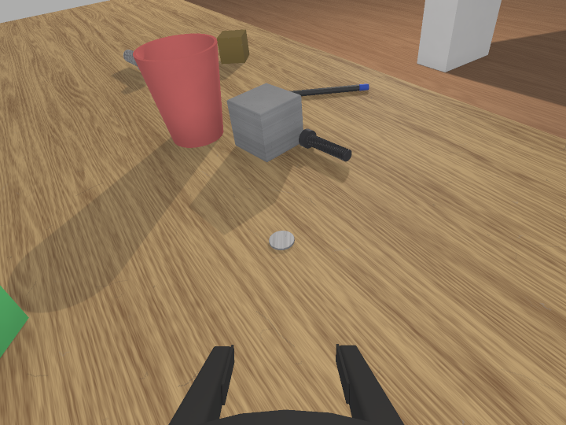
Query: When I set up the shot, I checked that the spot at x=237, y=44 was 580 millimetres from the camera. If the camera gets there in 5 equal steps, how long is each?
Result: 116 millimetres.
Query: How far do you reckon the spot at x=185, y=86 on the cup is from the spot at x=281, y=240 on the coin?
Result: 180 millimetres.
